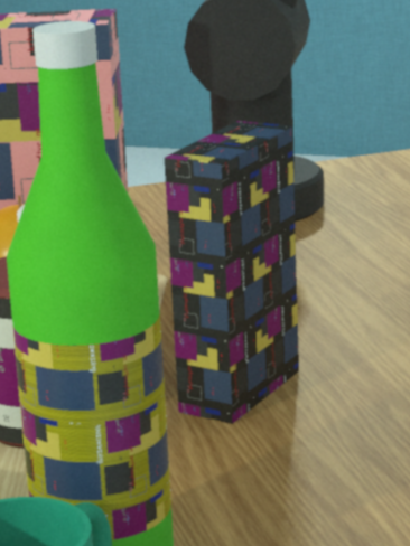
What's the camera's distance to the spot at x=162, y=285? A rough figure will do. 1.27 meters from the camera.
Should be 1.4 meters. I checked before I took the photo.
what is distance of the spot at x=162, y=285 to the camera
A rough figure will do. 1.4 meters from the camera.
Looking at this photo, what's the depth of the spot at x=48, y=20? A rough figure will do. The camera is 1.39 meters from the spot at x=48, y=20.
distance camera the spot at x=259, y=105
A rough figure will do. The camera is 1.53 meters from the spot at x=259, y=105.
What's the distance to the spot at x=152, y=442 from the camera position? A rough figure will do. 0.89 meters.
